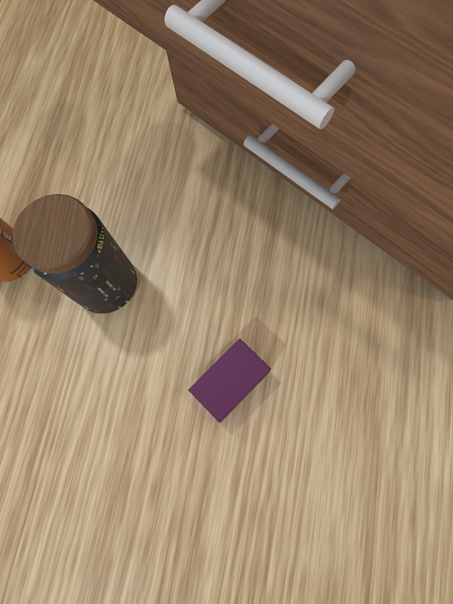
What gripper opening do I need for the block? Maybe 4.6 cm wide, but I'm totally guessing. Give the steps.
Depth: about 38.1 cm
Endpoints: (213, 364), (245, 396)
Size in the image = sqrt((245 - 213)^2 + (396 - 364)^2) = 45 px
Focal length: about 420 px
Actual size = depth * size in the image / focal length = 38.1 * 45 / 420 = 4.1 cm
